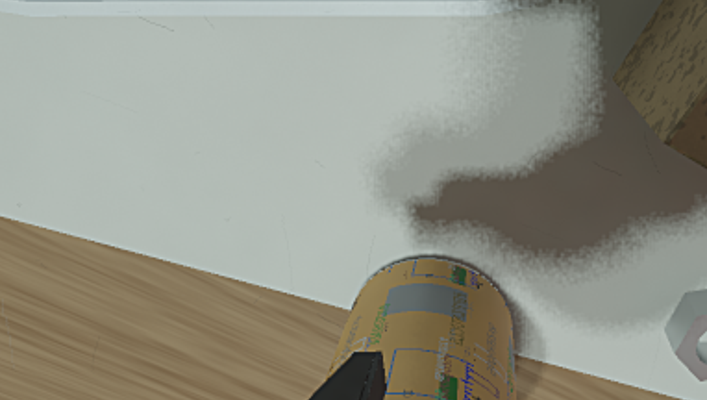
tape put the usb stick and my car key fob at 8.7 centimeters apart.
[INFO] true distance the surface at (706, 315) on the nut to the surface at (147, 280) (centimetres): 22
